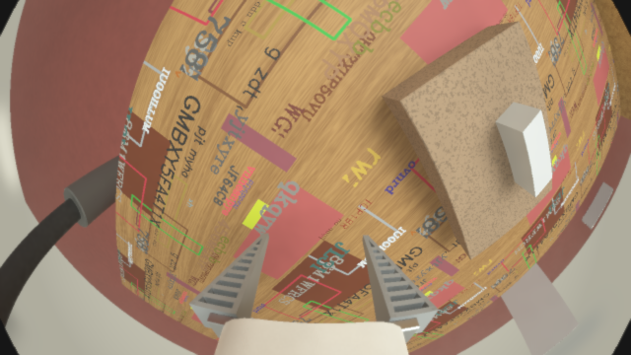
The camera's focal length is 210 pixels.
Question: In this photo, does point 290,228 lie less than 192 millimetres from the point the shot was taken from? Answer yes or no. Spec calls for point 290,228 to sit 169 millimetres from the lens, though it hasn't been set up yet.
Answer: no

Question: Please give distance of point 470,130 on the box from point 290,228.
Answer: 197 millimetres

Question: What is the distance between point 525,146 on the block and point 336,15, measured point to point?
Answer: 178 millimetres

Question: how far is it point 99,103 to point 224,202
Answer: 1418 millimetres

